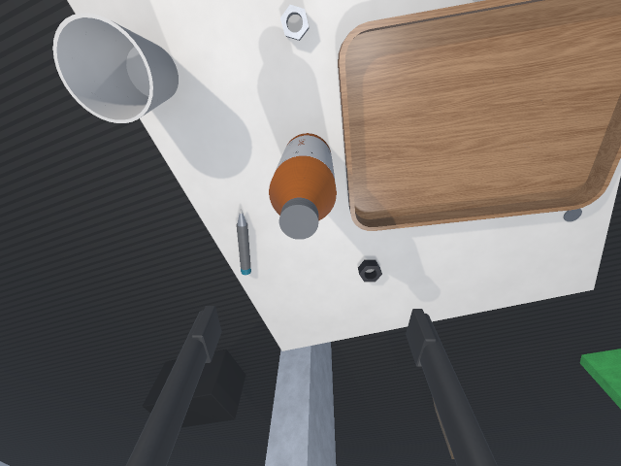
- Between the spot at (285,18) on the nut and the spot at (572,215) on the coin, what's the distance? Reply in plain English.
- Straight-line distance, the spot at (285,18) on the nut to the spot at (572,215) on the coin: 45.6cm.
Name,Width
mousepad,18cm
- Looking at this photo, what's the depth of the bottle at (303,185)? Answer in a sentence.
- Seen from the camera, the bottle at (303,185) lies at a depth of 22.2cm.
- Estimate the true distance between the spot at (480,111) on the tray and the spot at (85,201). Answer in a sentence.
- In the real scene, the spot at (480,111) on the tray and the spot at (85,201) are separated by 159.4cm, point to point.
